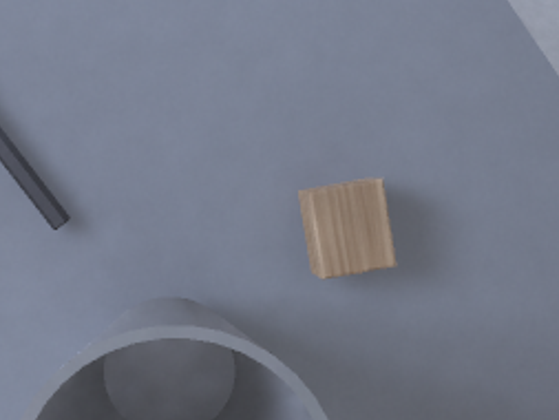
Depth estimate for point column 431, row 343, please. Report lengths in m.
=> 0.25 m.
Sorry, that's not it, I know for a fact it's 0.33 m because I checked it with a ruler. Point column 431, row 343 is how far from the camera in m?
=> 0.33 m.
